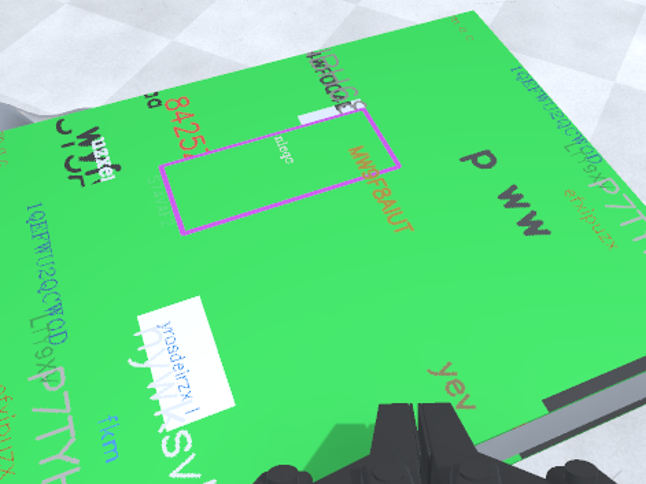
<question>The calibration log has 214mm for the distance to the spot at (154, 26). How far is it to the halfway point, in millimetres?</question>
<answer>107mm</answer>
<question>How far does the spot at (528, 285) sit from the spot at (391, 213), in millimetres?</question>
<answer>31mm</answer>
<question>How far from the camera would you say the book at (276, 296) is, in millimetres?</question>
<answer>123mm</answer>
